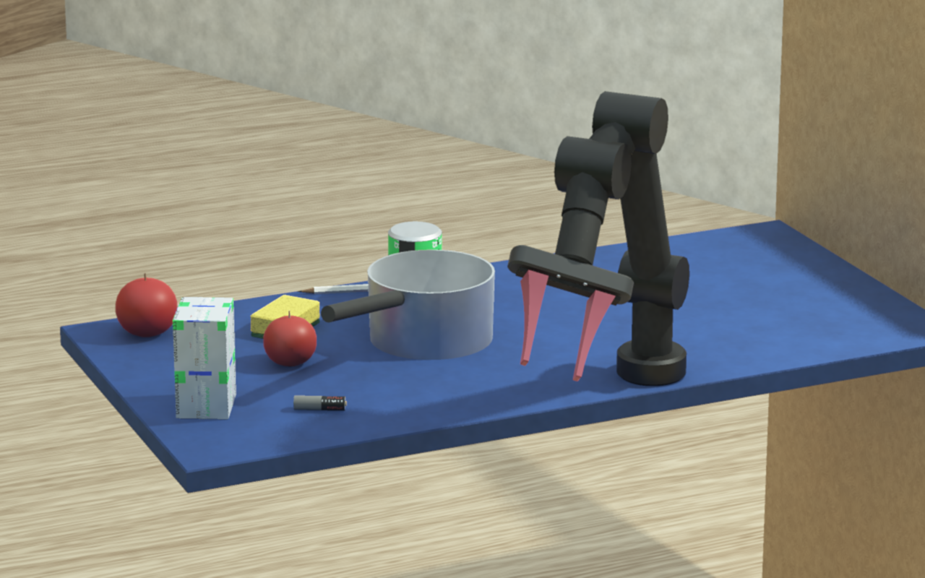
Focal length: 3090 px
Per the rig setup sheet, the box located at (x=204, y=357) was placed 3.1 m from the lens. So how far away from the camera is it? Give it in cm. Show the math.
Distance: about 310.0 cm (from the question)
No estimate is needed, so the answer is 310.0 cm.
